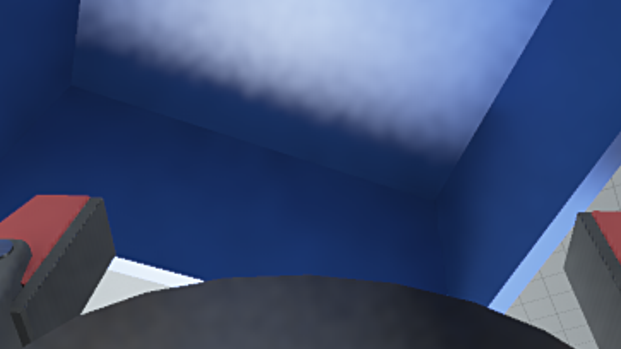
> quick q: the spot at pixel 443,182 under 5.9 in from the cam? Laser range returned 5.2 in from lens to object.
yes
